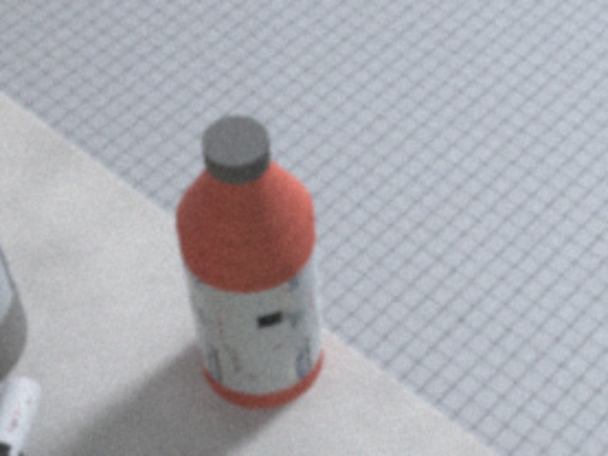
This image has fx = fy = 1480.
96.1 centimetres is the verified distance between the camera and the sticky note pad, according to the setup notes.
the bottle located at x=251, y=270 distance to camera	68.4 centimetres
